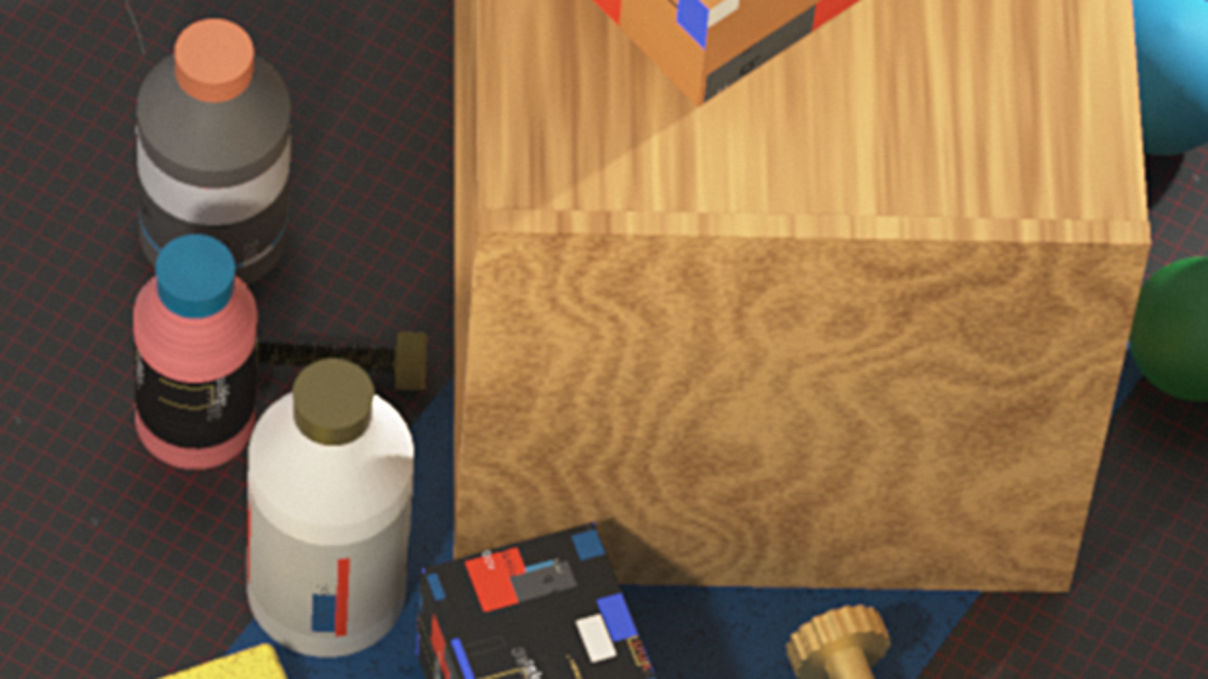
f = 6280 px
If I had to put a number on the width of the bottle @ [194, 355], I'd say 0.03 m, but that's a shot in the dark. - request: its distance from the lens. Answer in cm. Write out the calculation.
Actual span ≈ 4.6 cm
Edges: (134, 352), (254, 352)
Span in pixels = 254 - 134 = 120 px
Depth = focal length × actual span / span in pixels = 6280 × 4.6 / 120 = 240.7 cm
